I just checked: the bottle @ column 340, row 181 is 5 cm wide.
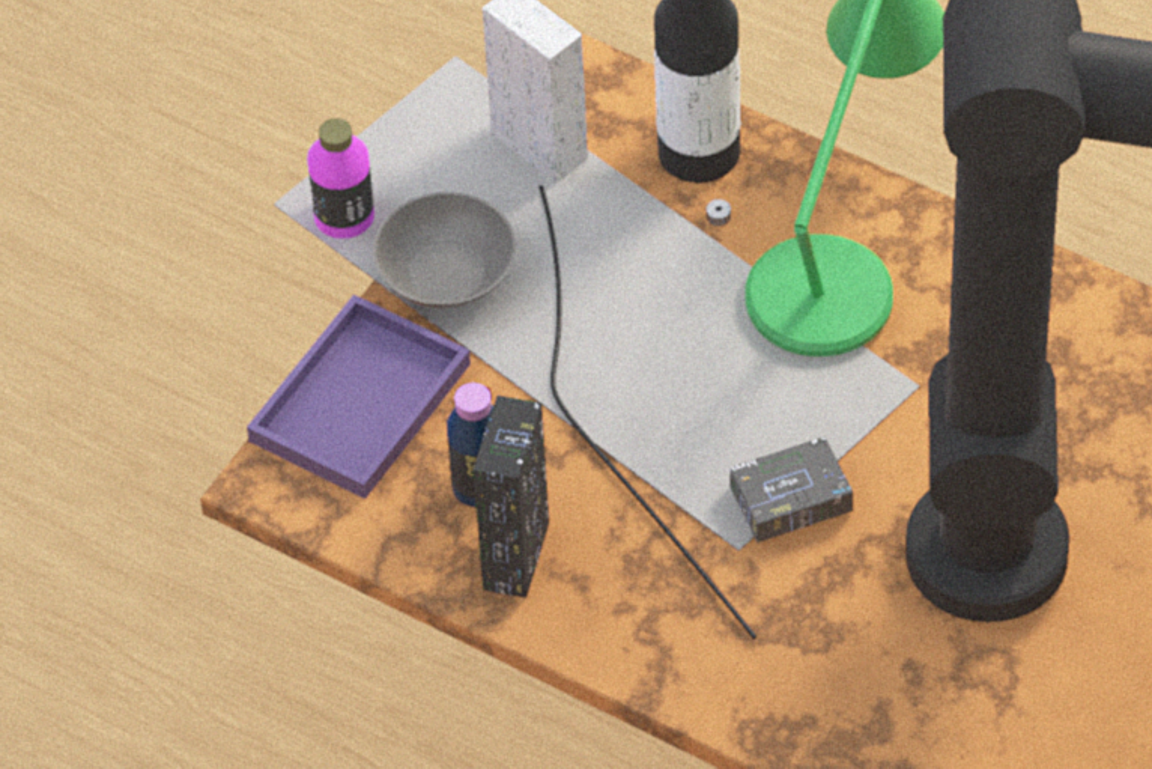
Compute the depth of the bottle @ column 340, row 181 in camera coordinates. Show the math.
Real size ≈ 5.0 cm (your figure)
Opposite edges: (311, 181), (371, 174)
Size in the image = √((371 − 311)² + (181 − 174)²) = 60 px
Focal length ≈ 5200 px
Depth = focal length × real size ÷ size in the image = 5200 × 5.0 ÷ 60 = 433.3 cm
